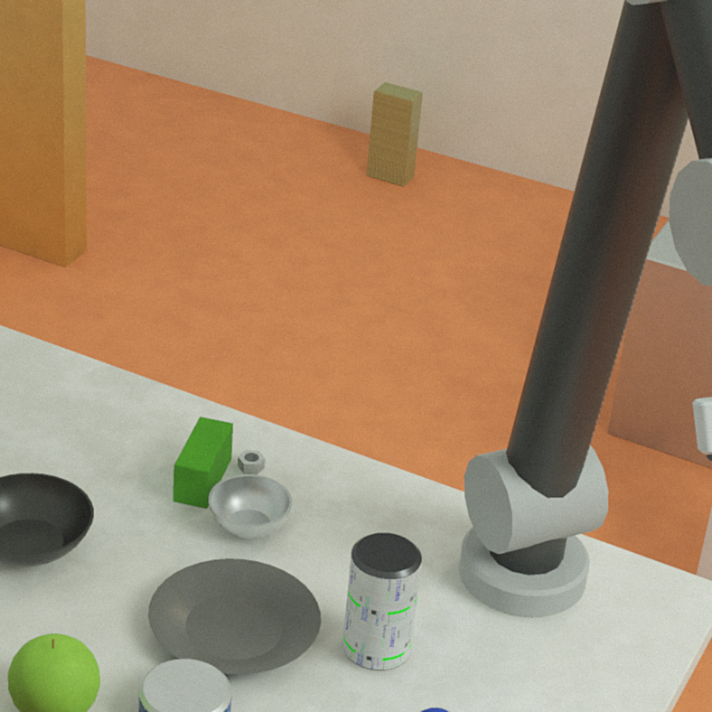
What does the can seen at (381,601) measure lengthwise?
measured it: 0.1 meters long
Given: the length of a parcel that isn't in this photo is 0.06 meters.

0.1 meters

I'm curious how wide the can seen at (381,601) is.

0.05 meters

